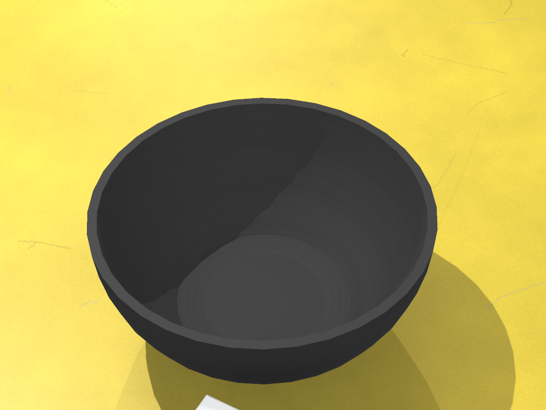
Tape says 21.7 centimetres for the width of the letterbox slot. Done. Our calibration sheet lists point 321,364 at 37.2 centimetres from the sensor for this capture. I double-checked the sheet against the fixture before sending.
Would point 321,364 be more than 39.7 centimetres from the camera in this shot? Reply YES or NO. NO.
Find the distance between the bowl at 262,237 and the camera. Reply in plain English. The depth at the bowl at 262,237 is 45.7 centimetres.
